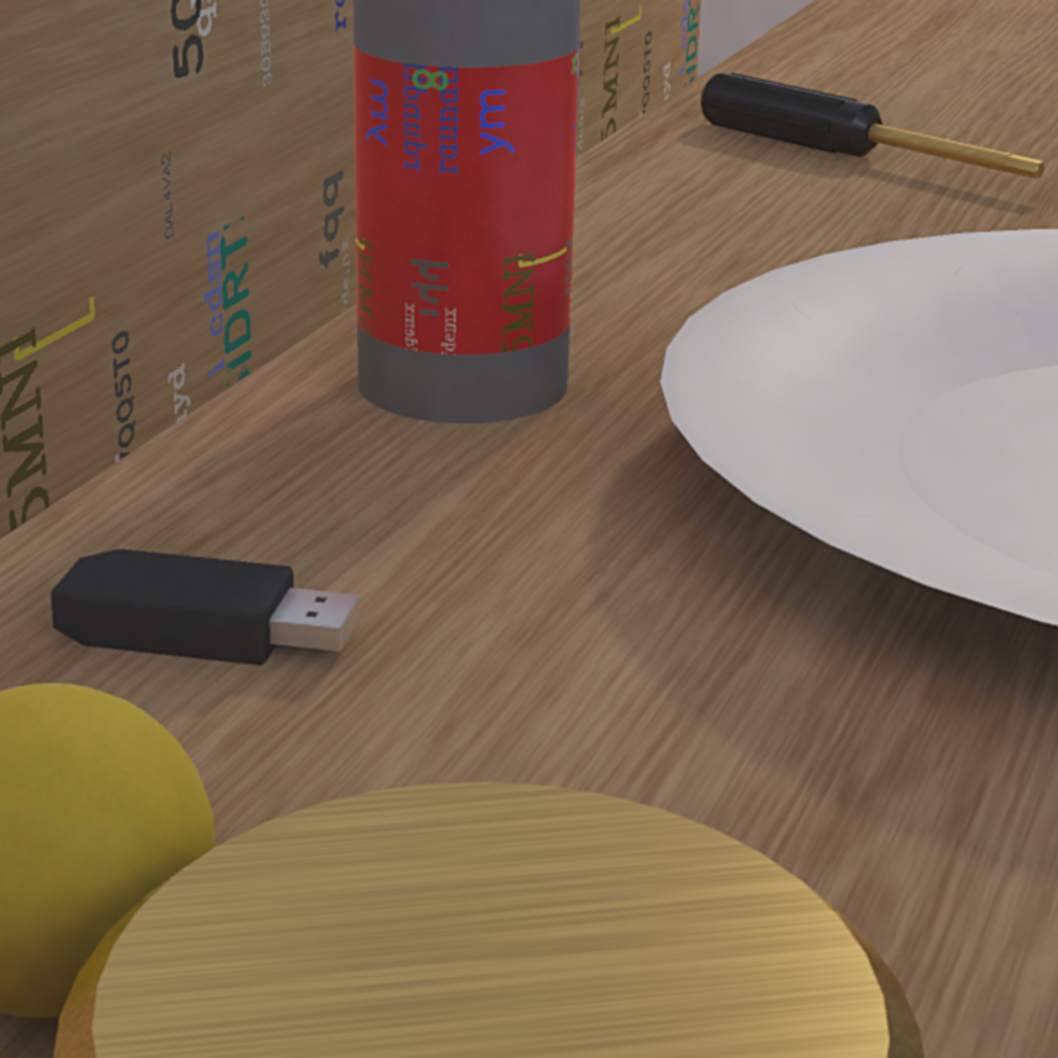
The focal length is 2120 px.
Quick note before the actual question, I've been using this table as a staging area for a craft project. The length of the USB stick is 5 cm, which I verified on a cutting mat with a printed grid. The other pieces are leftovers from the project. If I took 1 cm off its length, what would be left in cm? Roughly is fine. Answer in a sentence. That would be 4 cm.
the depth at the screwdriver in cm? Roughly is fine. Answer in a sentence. The depth at the screwdriver is 62 cm.
